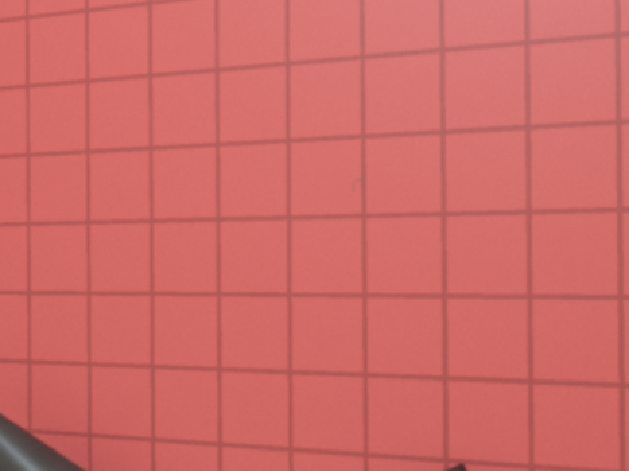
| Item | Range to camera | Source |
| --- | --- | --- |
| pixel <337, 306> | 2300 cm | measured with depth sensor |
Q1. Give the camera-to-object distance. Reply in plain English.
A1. I think there's been a mix-up: it looks like 13.7 cm, not 2300 cm.

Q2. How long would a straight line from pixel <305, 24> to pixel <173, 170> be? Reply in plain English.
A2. I get 3.4 cm.

